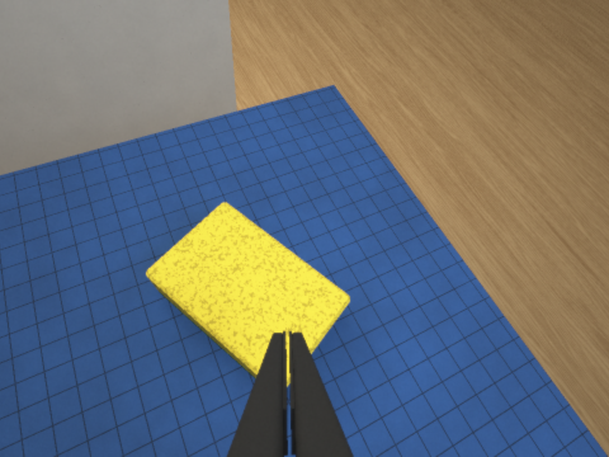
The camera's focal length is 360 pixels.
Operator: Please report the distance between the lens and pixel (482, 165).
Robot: Roughly 59.5 in
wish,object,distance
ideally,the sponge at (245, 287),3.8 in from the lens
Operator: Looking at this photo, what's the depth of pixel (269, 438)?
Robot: Roughly 3.3 in
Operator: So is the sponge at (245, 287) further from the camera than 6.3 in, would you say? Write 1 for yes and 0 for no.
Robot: 1
